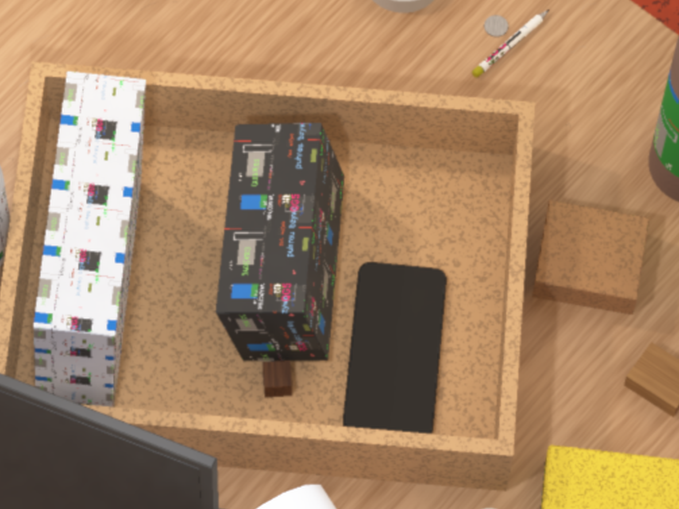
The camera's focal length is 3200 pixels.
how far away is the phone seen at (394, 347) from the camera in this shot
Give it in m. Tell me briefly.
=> 2.51 metres from the camera.
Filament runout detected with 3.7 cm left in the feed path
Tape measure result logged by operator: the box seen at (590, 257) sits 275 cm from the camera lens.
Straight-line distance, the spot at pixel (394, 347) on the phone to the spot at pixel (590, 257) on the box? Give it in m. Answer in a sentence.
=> It comes to 0.19 metres.
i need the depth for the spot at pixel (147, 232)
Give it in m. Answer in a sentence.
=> The depth is 2.78 metres.
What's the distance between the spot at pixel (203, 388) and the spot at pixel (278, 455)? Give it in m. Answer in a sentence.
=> It comes to 0.1 metres.
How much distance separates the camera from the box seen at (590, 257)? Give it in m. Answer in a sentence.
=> No need to estimate: it's 2.75 metres.
